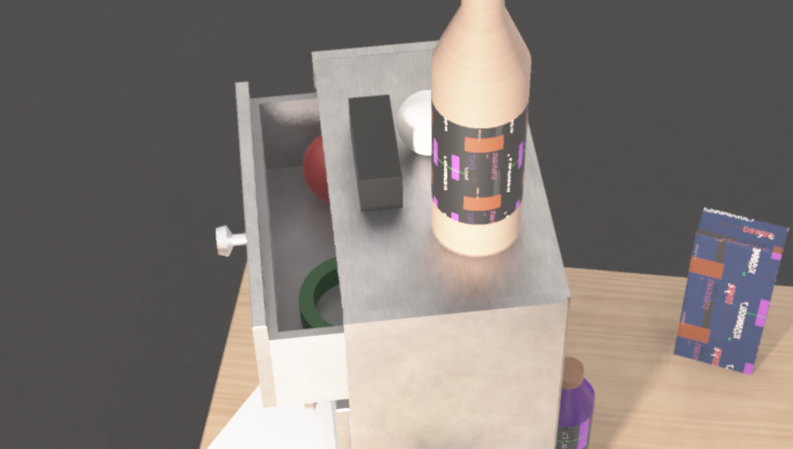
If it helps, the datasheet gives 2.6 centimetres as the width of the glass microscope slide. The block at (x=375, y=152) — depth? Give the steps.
True span ≈ 3.7 cm
Edges: (354, 155), (397, 149)
Span in pixels = √((397 − 354)² + (155 − 149)²) = 43 px
Focal length ≈ 1580 px
Depth = focal length × true span ÷ span in pixels = 1580 × 3.7 ÷ 43 = 136.0 cm
